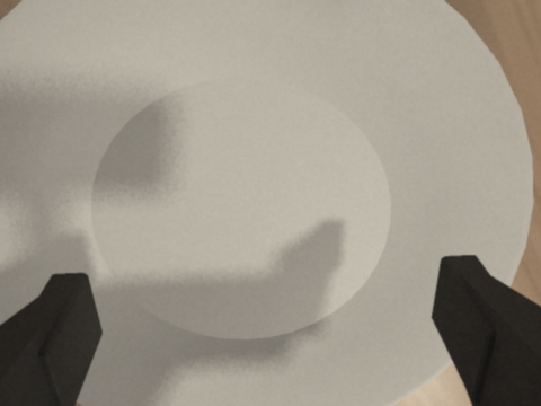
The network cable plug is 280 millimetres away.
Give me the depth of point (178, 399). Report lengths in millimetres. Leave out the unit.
209
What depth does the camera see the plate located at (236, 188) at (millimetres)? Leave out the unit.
177
